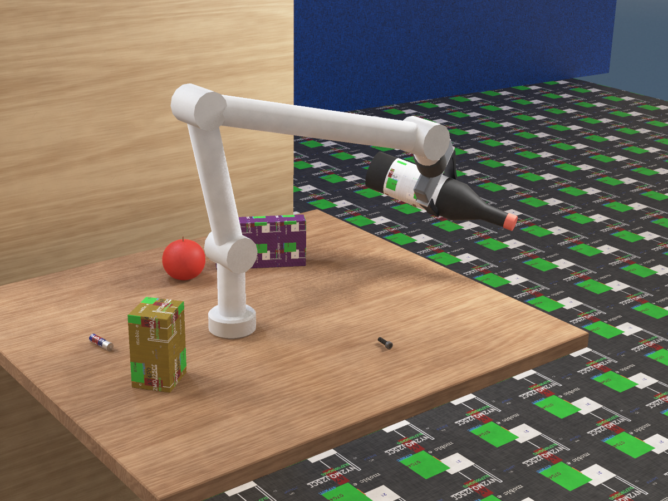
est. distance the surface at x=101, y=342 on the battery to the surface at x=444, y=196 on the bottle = 0.71 m
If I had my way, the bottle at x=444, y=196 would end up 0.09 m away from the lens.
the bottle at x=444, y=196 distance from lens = 2.14 m
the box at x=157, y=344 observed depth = 1.69 m
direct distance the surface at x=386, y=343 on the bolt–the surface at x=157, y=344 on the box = 0.4 m
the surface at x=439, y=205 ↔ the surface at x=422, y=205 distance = 0.1 m
